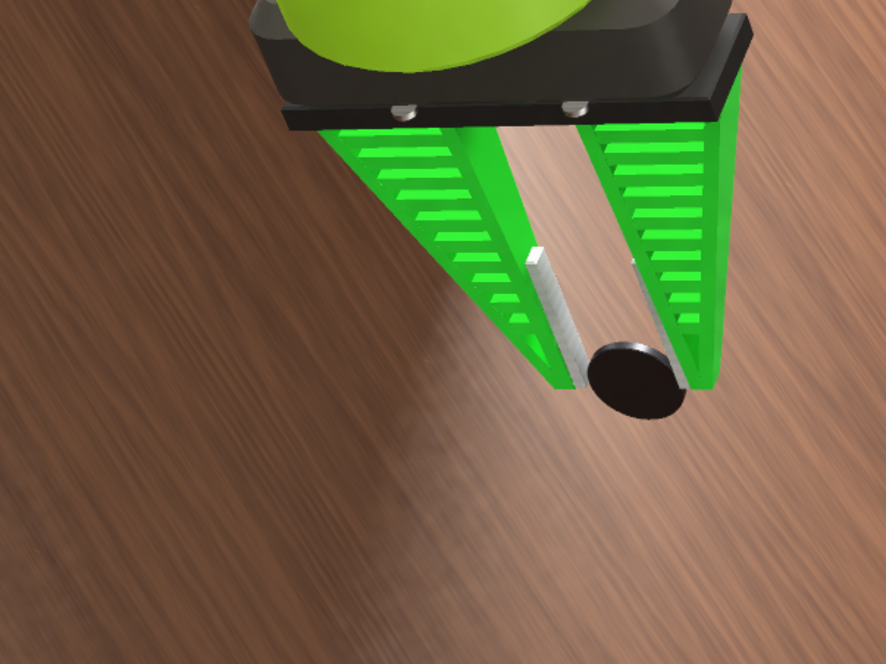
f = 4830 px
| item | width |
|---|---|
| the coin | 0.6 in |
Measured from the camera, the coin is 28.9 in away.
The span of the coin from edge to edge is 0.6 in.
